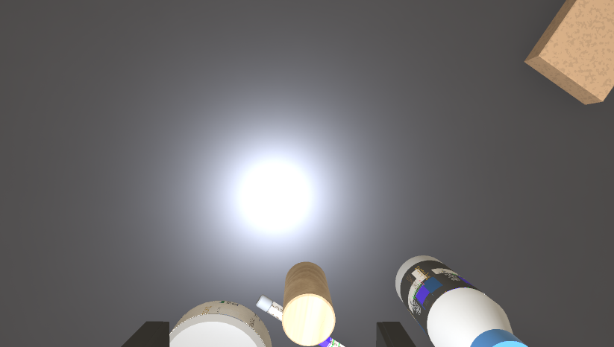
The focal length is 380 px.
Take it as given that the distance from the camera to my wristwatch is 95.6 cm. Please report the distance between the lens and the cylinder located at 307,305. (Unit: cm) ~24.3 centimeters
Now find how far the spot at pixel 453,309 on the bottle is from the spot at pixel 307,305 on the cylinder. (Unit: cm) ~8.8 centimeters
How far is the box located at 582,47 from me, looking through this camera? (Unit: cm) ~29.6 centimeters
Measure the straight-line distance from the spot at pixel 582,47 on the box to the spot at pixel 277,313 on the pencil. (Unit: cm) ~31.8 centimeters
